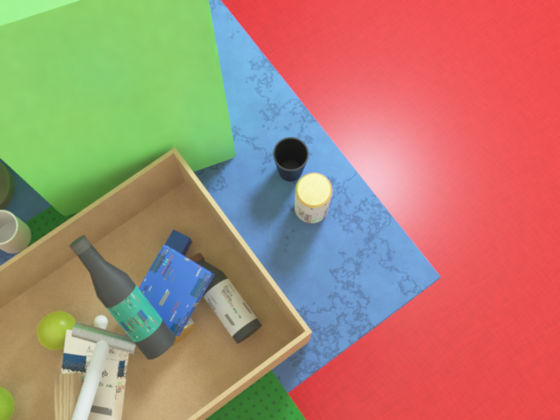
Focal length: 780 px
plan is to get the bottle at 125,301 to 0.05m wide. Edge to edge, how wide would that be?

around 0.06m

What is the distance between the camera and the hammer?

around 1.3m

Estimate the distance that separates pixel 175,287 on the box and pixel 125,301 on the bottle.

around 0.13m

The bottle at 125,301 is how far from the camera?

around 1.25m

